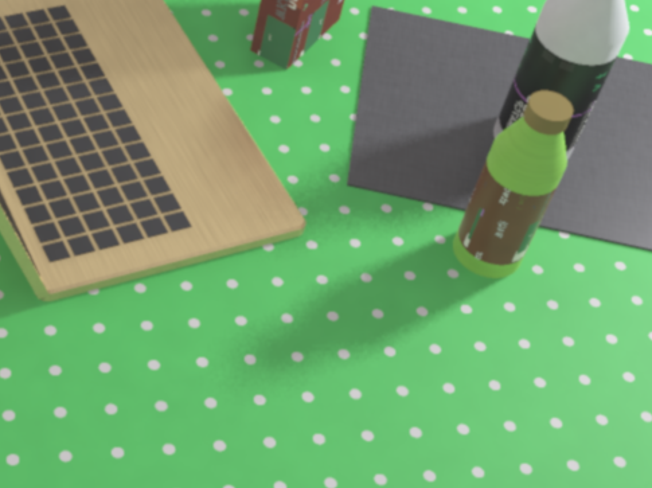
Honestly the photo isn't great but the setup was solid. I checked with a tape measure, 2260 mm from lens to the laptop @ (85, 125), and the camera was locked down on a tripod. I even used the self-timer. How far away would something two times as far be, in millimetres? It works out to 4520 mm.
